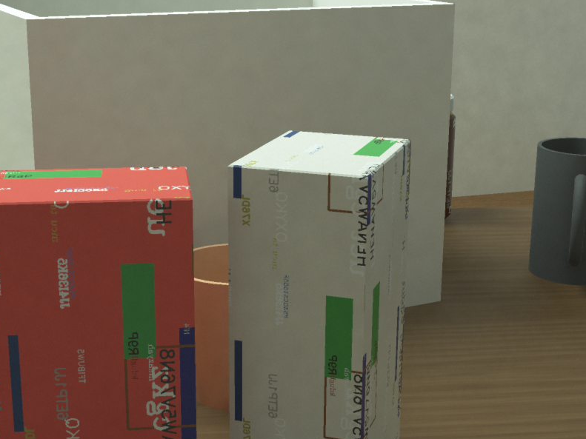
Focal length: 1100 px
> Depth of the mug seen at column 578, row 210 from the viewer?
roughly 810 mm
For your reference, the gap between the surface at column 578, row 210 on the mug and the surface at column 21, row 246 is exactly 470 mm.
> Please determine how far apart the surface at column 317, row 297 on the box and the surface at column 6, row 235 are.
roughly 141 mm
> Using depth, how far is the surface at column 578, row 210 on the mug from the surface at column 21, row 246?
470 mm
